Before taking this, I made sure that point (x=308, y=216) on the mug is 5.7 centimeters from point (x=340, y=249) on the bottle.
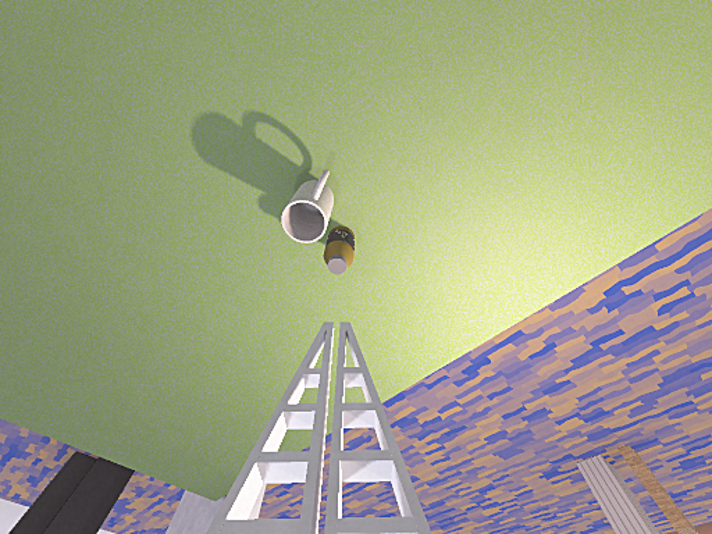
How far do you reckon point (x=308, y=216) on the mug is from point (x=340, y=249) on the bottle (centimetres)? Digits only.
5.7

